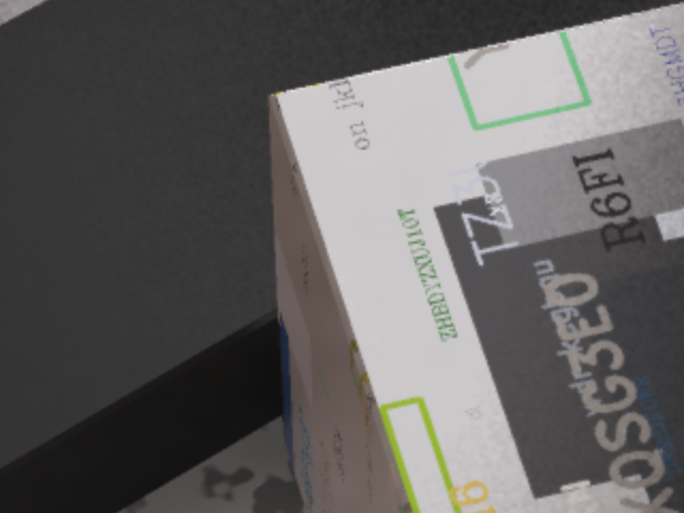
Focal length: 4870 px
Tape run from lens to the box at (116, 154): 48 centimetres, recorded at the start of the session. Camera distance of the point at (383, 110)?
43.4 centimetres

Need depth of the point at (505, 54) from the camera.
43.8 centimetres

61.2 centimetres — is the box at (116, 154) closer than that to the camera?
yep

